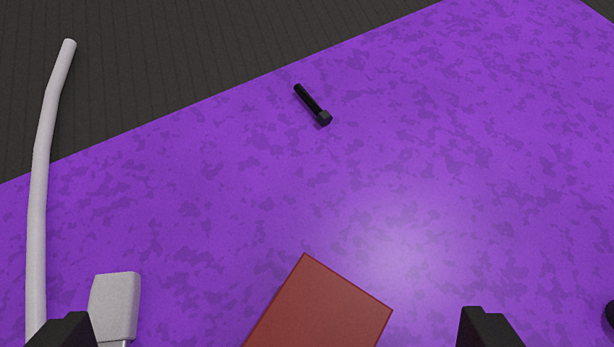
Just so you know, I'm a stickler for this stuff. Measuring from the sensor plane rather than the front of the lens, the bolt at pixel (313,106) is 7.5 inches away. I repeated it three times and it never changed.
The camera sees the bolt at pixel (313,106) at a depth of 7.5 inches.
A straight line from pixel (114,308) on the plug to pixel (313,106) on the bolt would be 5.1 inches long.
